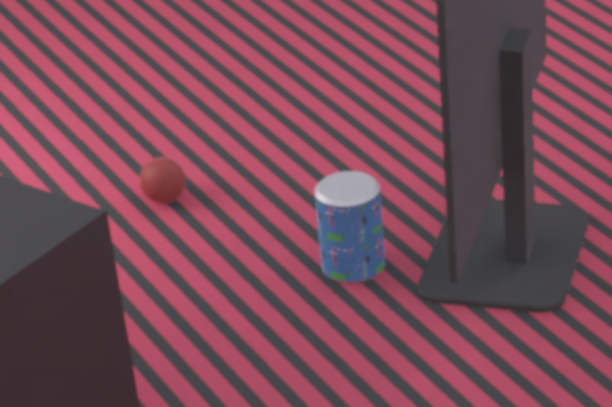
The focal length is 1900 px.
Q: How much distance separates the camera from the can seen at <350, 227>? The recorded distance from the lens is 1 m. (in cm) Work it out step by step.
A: Depth = 100.0 cm, as given
No estimate is needed, so the answer is 100.0 cm.
